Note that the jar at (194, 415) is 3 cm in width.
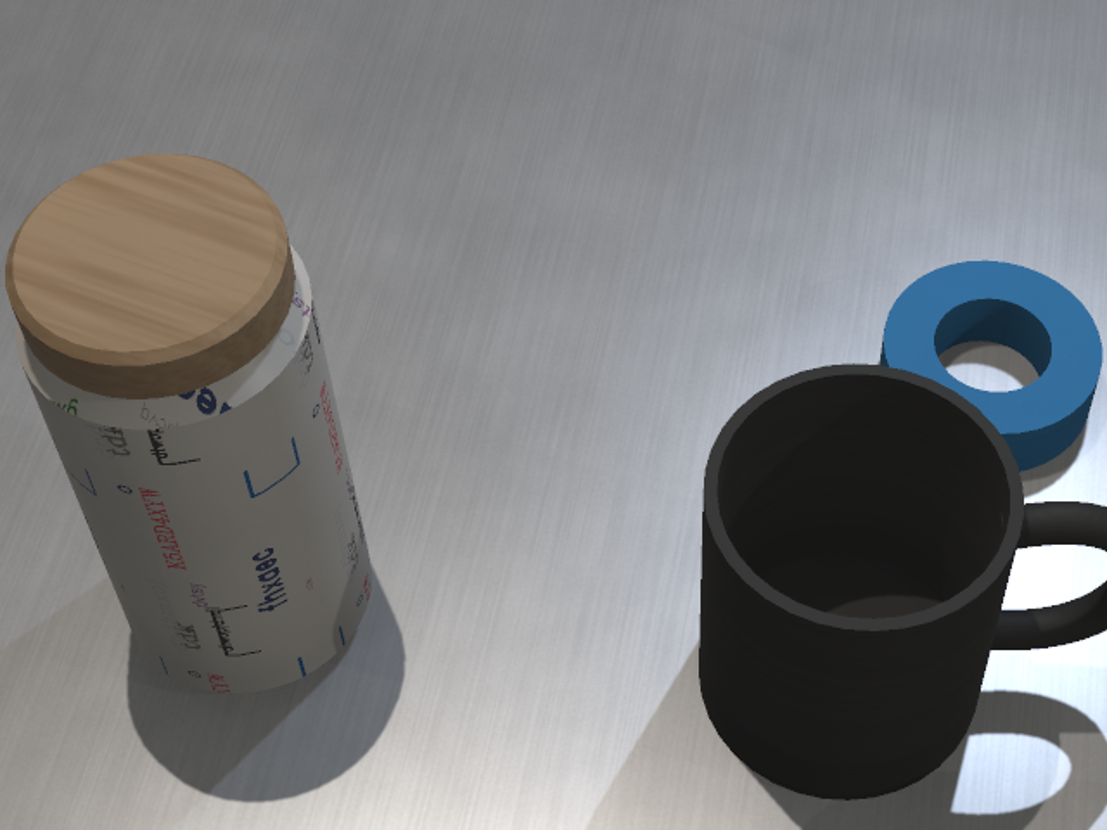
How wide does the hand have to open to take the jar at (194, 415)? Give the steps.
Real size ~ 3.0 cm (given)
No estimate is needed, so the answer is 3.0 cm.
